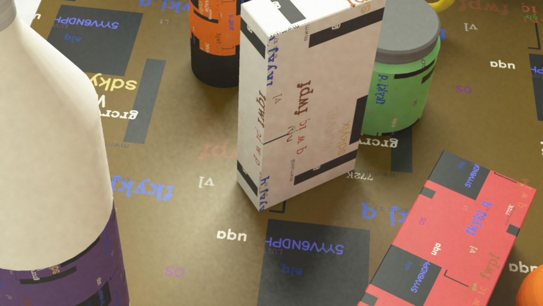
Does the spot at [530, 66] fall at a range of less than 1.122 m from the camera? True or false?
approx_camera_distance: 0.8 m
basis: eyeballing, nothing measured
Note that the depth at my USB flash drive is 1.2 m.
true
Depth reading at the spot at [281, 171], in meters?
0.653 m
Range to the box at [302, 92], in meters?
0.595 m
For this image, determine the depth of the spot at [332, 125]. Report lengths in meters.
0.645 m
